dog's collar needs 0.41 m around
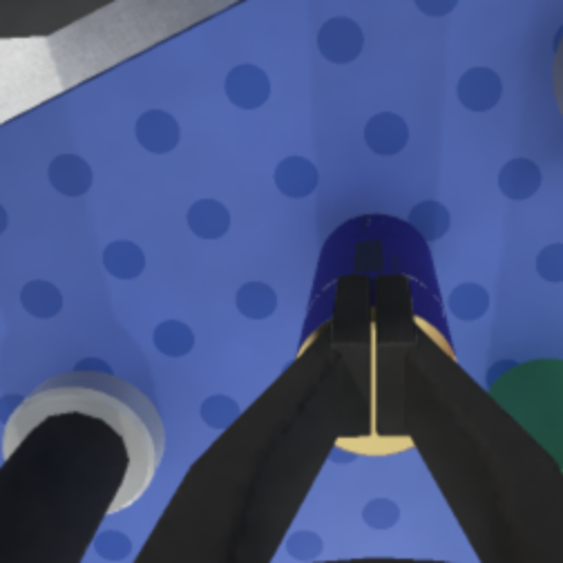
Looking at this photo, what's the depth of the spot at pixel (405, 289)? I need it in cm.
14.5 cm
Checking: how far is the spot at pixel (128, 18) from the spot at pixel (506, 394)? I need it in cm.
90.5 cm
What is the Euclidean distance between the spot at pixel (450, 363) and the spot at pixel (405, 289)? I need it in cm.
3.3 cm
